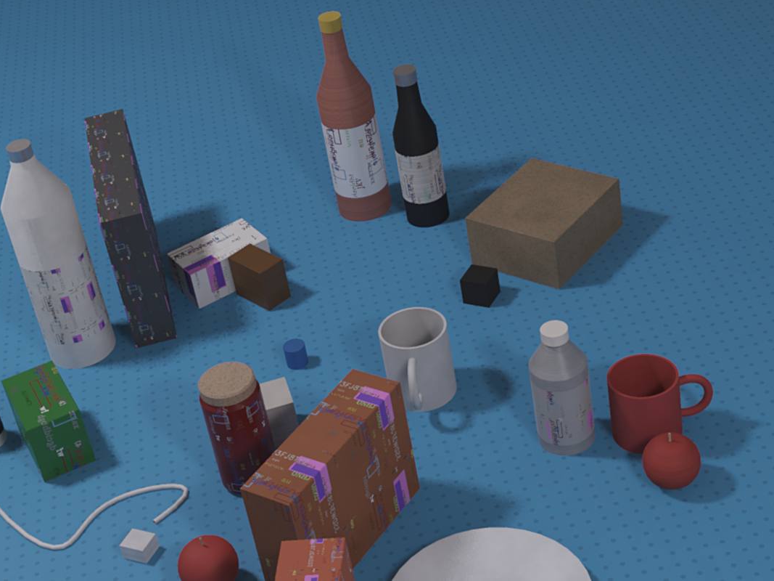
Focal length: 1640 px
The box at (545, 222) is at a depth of 6.9 ft.
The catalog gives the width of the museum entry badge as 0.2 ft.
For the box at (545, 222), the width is 0.6 ft.
